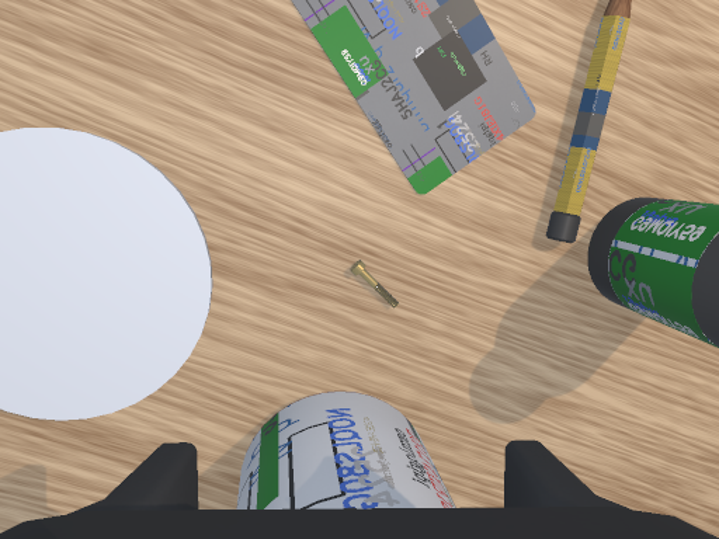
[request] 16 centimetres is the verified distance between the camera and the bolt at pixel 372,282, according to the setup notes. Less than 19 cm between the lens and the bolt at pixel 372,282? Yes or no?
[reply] Yes
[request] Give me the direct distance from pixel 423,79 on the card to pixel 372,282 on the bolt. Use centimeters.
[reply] Straight line: 5.6 cm.
